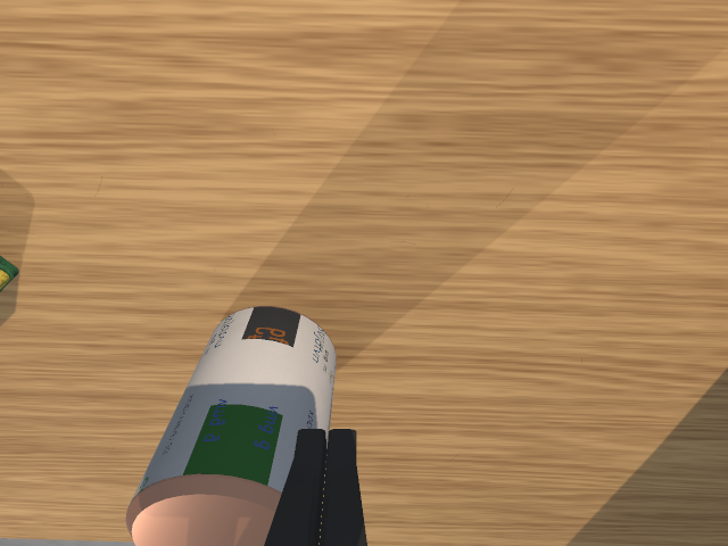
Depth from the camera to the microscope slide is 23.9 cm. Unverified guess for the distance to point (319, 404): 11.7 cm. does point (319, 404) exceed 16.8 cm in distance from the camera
yes
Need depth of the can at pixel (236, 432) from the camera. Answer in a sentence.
The camera is separated from the can at pixel (236, 432) by 17.1 cm.
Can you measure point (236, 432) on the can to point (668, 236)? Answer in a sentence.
The straight-line distance between point (236, 432) on the can and point (668, 236) is 22.1 cm.
